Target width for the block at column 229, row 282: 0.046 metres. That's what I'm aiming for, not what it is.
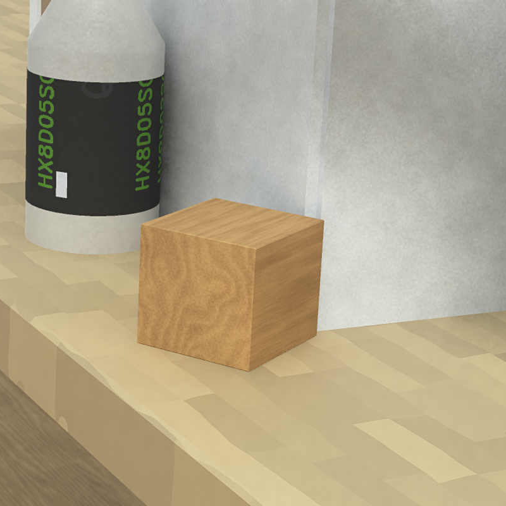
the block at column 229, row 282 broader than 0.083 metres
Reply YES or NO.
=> NO
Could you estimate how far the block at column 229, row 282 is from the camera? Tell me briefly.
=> 0.497 metres.
